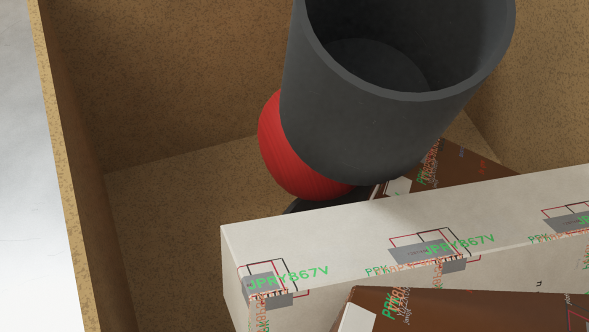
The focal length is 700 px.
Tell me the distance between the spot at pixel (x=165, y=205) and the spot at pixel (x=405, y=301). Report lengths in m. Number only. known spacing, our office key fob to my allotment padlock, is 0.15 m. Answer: 0.231
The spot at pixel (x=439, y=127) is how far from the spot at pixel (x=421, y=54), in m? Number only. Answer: 0.069
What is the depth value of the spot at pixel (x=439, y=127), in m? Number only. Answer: 0.254
